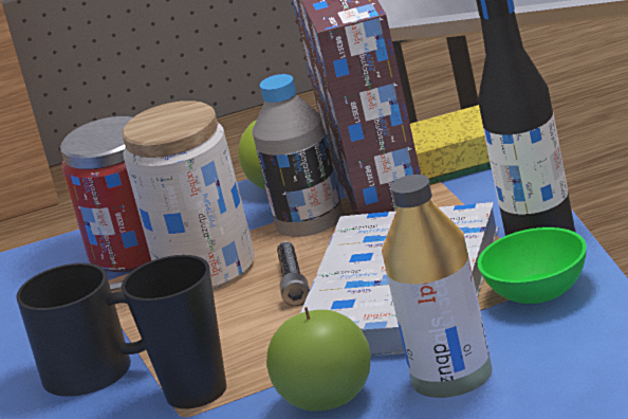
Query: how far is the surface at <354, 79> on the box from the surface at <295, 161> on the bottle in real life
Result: Around 0.1 m, point to point.
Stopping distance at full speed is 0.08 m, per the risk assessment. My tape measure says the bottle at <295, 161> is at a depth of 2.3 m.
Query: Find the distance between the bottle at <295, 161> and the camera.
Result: 2.3 m, going by the figure you gave.
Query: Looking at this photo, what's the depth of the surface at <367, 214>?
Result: That's 2.29 m.
